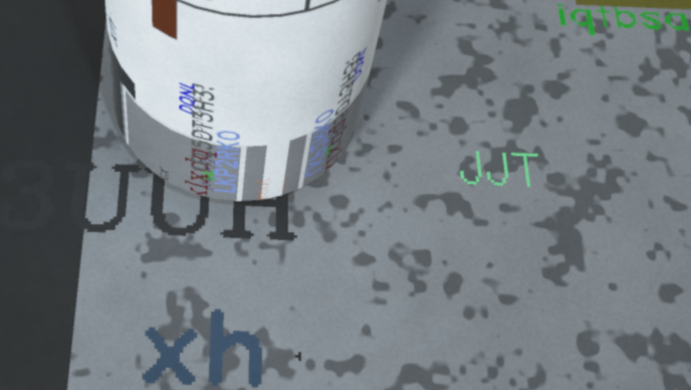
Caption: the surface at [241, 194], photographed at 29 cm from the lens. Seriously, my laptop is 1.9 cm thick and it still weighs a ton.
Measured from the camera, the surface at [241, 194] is 29 cm away.
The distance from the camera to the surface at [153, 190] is 29.8 cm.
